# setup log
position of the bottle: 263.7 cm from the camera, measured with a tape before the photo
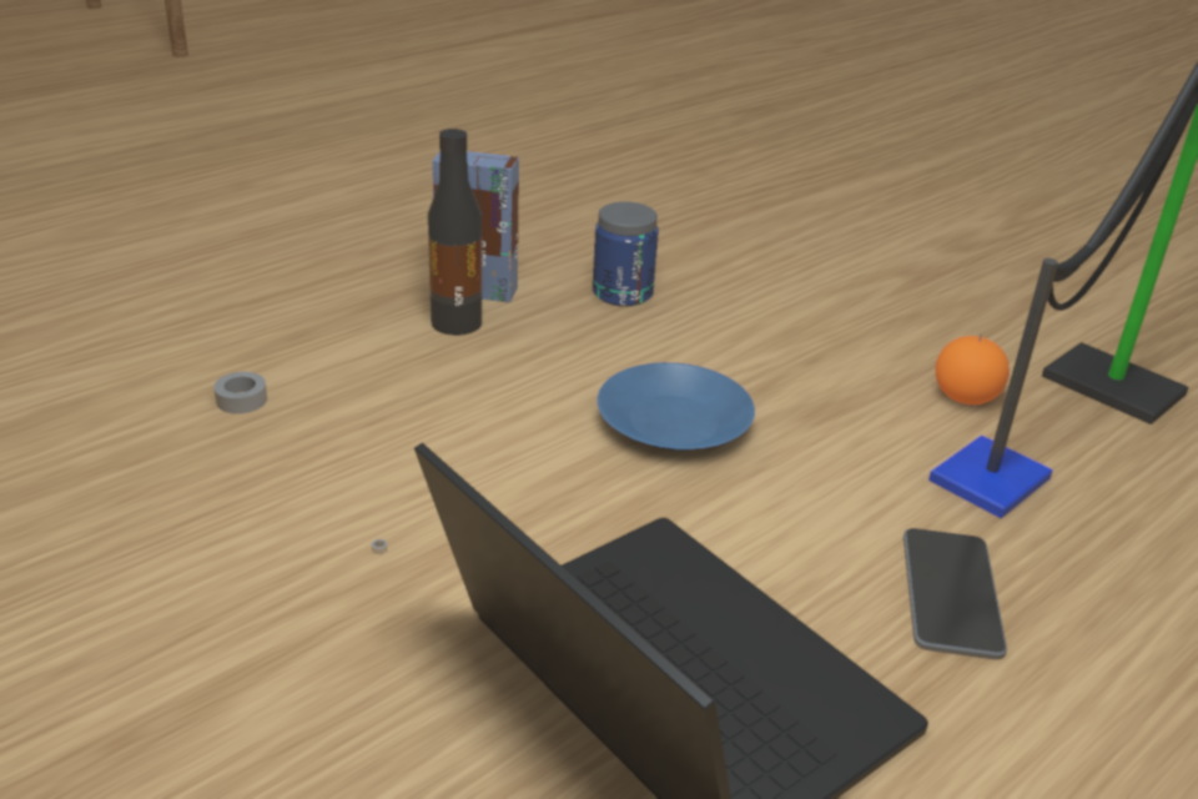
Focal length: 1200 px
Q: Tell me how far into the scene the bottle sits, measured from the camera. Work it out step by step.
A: Depth ≈ 263.7 cm (from the question)
No estimate is needed, so the answer is 263.7 cm.
